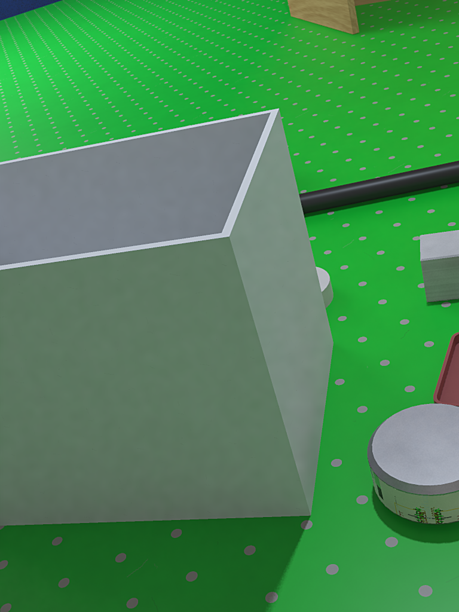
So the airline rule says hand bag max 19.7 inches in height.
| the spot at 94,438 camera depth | 20.8 inches |
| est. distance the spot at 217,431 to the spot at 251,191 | 6.1 inches |
